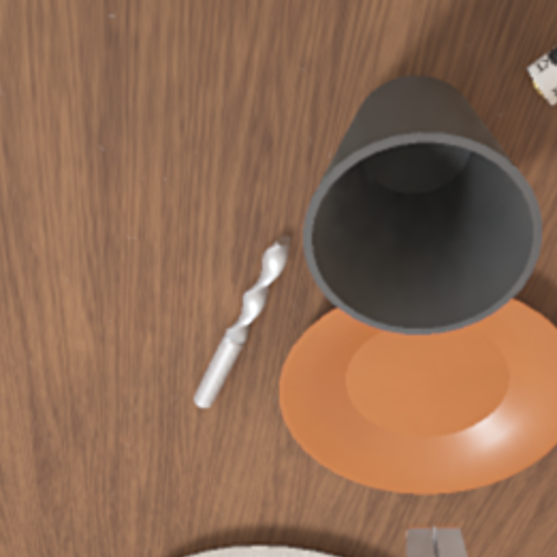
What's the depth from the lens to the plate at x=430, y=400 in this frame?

37.6 cm.

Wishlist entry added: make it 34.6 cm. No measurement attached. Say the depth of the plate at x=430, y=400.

37.6 cm.

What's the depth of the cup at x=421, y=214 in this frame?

28.6 cm.

